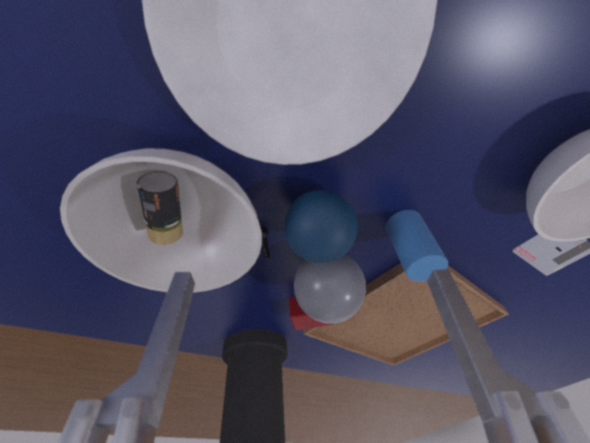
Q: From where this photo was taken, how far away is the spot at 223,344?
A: Approximately 39.8 cm.
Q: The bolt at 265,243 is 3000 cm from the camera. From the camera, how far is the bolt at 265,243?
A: 3000 cm can't be right. It looks like about 26.6 cm.
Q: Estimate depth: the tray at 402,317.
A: Approximately 38.6 cm.
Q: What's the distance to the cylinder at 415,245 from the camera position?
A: Approximately 23.1 cm.
